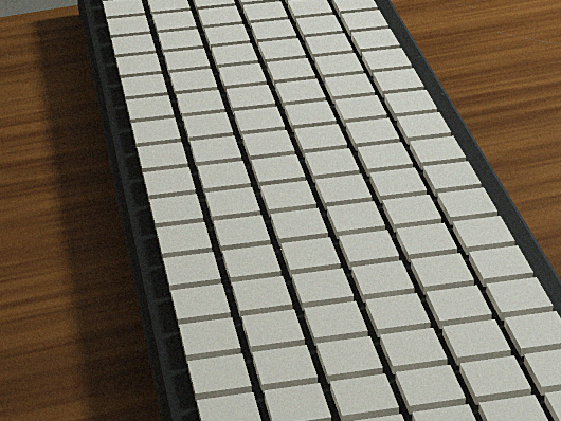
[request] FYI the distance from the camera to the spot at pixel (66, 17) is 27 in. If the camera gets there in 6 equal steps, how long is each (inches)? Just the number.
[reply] 4.5
